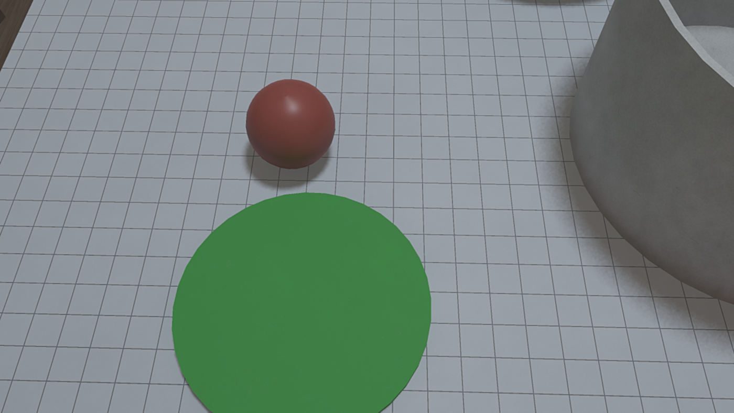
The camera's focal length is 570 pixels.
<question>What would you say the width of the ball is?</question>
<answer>0.038 m</answer>
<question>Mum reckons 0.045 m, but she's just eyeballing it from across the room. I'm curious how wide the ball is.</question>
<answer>0.038 m</answer>
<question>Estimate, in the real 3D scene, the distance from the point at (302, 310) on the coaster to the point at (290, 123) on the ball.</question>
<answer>0.076 m</answer>
